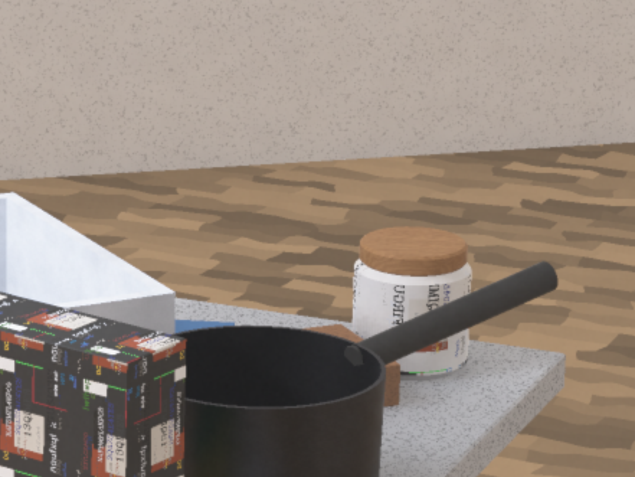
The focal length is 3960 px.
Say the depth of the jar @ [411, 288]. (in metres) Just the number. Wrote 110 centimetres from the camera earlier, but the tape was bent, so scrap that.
2.86

